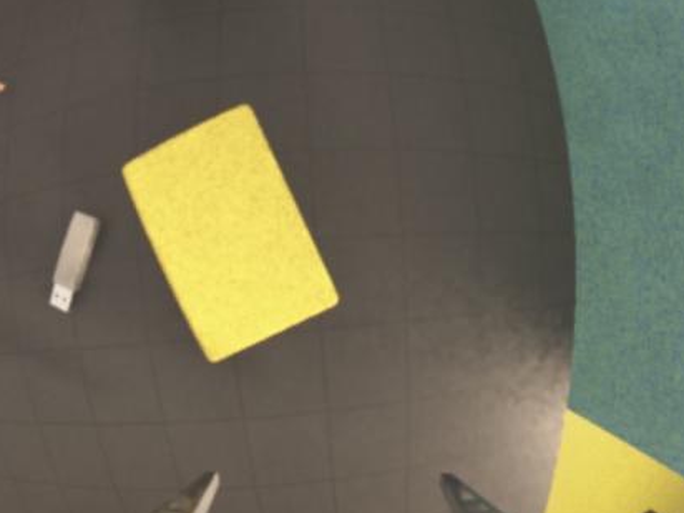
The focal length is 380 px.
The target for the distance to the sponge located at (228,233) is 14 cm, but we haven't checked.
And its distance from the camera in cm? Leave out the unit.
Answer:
13.7
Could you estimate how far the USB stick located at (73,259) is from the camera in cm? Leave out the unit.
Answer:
15.5
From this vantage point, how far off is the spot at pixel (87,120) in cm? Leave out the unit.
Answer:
16.3
